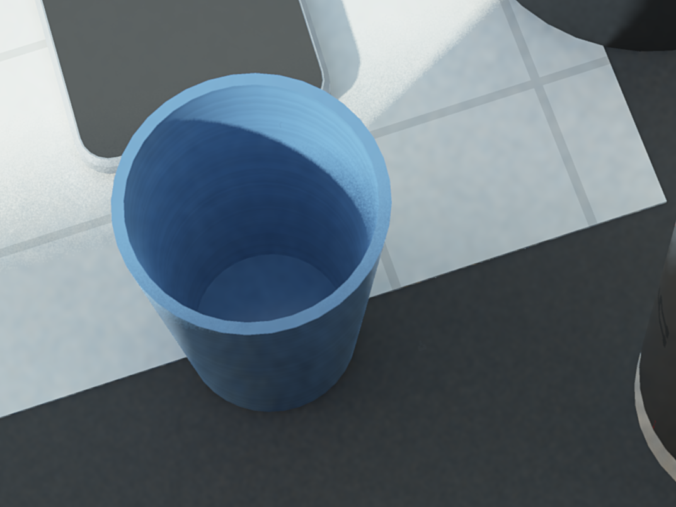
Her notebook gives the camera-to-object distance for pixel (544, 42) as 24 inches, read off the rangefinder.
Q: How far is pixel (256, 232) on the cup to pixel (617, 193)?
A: 3.4 inches
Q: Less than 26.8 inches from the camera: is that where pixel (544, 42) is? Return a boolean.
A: True
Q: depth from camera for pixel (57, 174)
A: 23.7 inches
